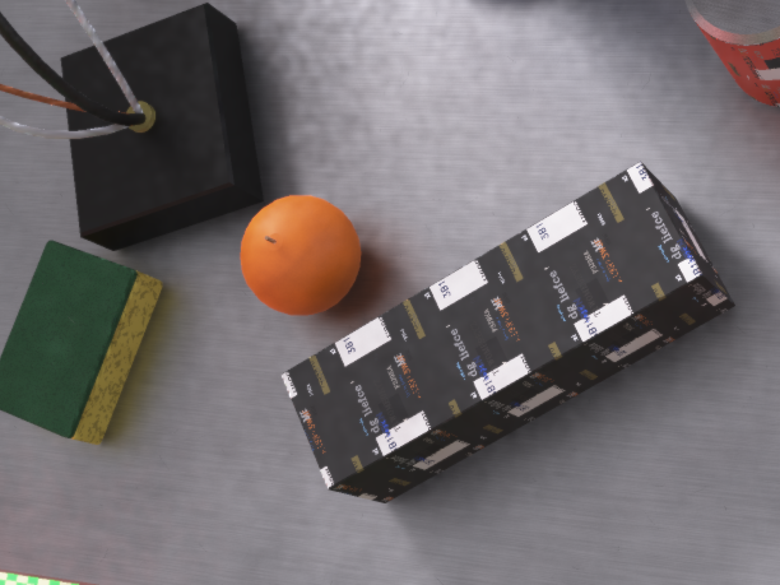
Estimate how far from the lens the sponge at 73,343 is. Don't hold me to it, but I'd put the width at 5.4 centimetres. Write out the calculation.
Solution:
Actual size ~ 7.9 cm
Endpoints: (15, 320), (130, 365)
Size in the image = sqrt((130 - 15)**2 + (365 - 320)**2) = 123 px
Focal length ~ 1650 px
Depth = focal length * actual size / size in the image = 1650 * 7.9 / 123 = 106.0 cm
